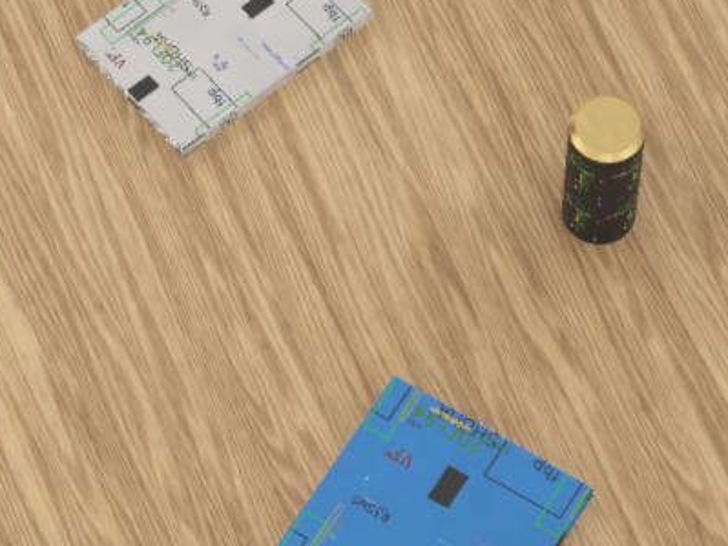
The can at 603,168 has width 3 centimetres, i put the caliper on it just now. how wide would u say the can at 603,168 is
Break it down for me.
Real size ≈ 3.0 cm (your figure)
Answer: 3.0 cm
